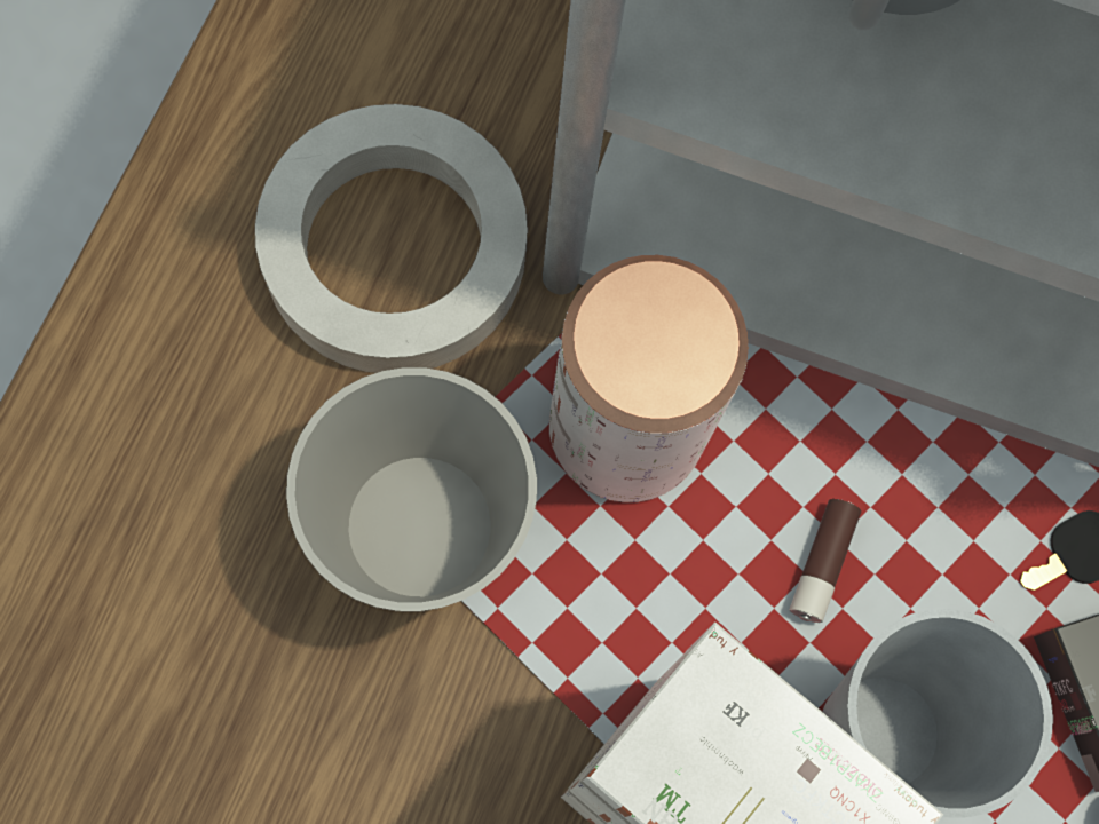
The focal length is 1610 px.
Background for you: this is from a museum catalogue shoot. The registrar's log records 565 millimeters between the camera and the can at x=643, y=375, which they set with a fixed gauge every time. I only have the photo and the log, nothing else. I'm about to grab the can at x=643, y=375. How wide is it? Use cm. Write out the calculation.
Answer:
Distance ≈ 56.5 cm (as stated)
Edges: (562, 335), (719, 419)
Size in pixels = √((719 − 562)² + (419 − 335)²) = 178 px
Physical size = distance × size in pixels / focal length = 56.5 × 178 / 1610 = 6.2 cm
